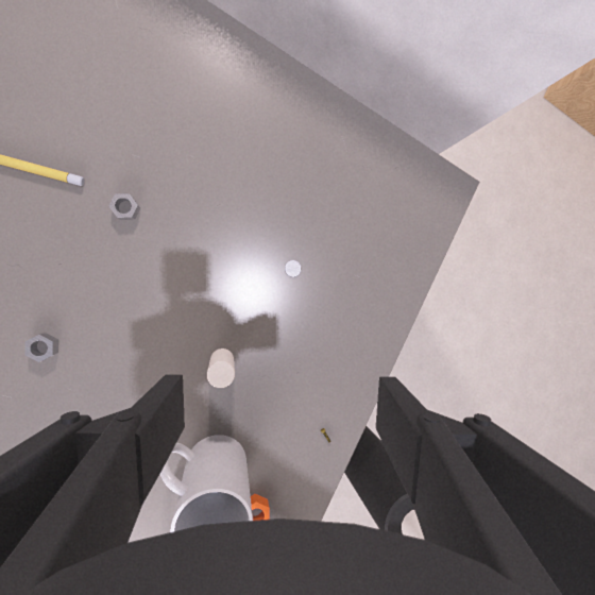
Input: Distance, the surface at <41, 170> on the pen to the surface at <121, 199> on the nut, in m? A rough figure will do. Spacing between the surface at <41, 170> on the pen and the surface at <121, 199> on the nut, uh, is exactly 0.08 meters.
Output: 0.08 meters.
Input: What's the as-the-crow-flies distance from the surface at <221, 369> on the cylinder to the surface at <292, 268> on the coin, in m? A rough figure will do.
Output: About 0.15 meters.
